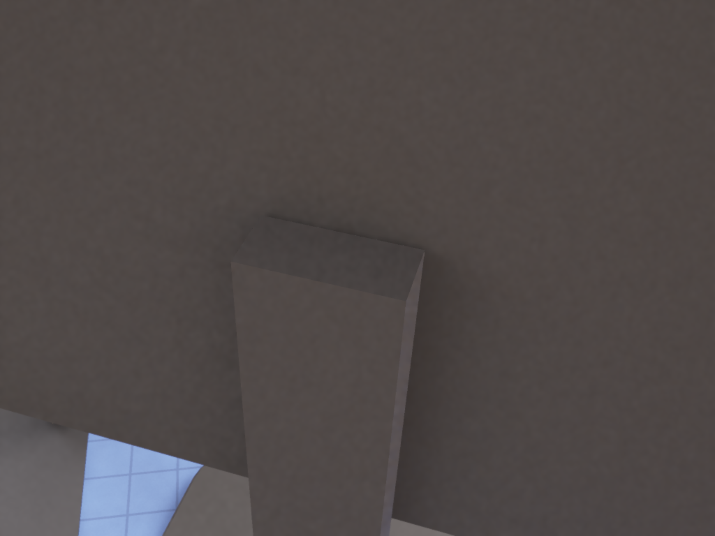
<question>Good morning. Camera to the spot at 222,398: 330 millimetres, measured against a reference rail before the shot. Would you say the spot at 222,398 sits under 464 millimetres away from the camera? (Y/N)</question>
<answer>Y</answer>
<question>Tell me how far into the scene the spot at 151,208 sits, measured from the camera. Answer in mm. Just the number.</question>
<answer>273</answer>
